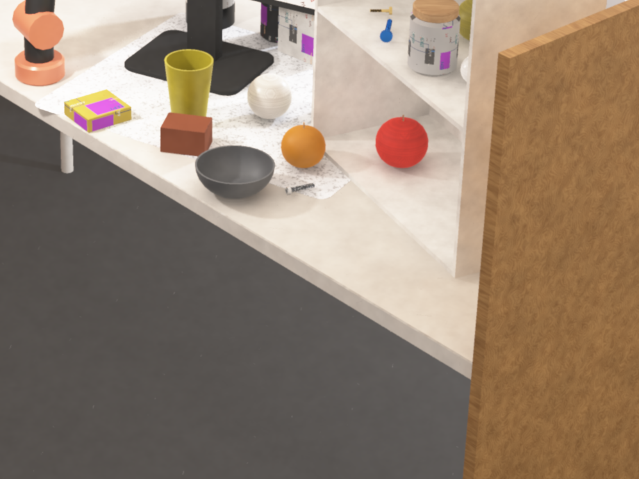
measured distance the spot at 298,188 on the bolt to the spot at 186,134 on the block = 0.21 m
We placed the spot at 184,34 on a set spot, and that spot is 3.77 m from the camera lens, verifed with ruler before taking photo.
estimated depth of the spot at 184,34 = 3.77 m
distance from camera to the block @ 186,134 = 3.4 m
